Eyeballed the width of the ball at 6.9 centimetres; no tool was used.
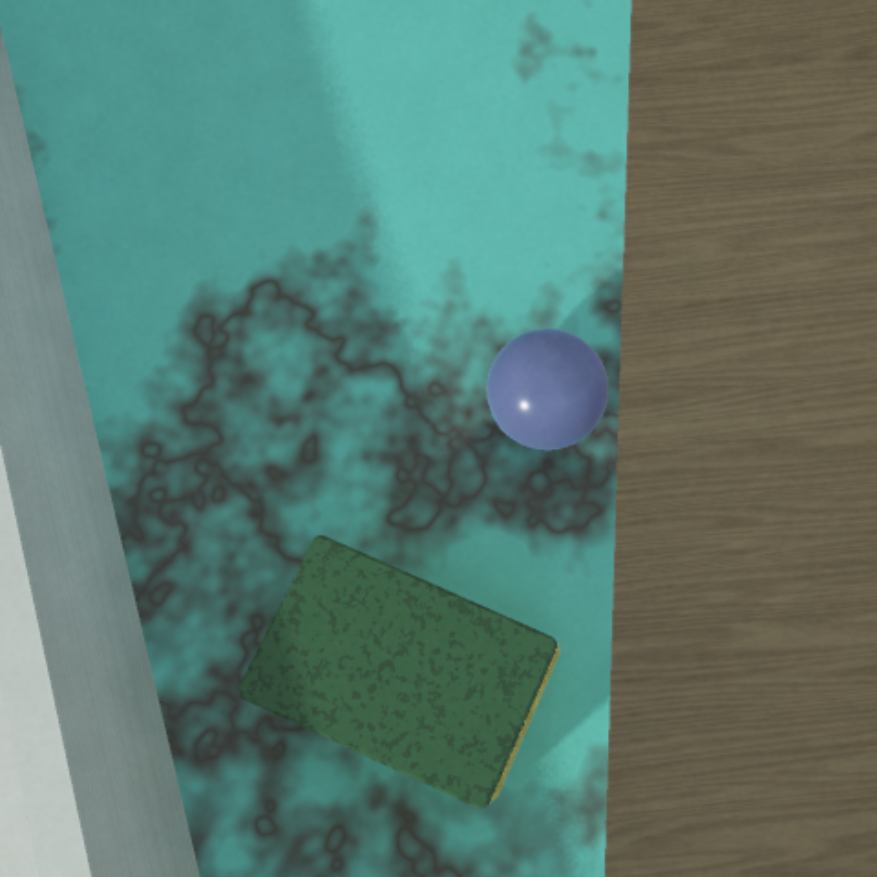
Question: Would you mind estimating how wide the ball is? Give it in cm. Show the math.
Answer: Distance ≈ 36.2 cm
Endpoints: (486, 389), (607, 389)
Size in the image = 607 − 486 = 121 px
Focal length ≈ 1060 px
Actual size = distance × size in the image / focal length = 36.2 × 121 / 1060 = 4.1 cm
